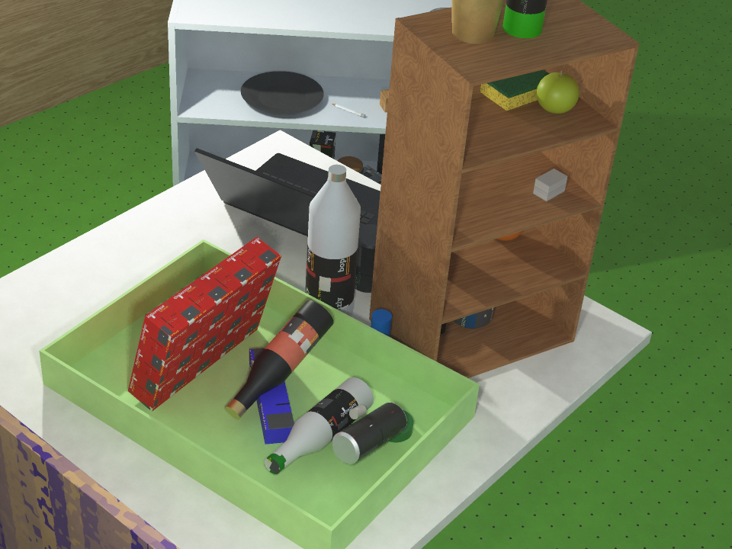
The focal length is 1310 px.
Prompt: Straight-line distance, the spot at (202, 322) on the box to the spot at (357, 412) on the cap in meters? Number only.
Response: 0.29

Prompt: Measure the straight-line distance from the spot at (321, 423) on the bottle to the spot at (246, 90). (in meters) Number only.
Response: 1.77

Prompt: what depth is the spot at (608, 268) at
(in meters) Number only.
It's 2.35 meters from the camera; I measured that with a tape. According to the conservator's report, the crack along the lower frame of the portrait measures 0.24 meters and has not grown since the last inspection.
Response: 2.35

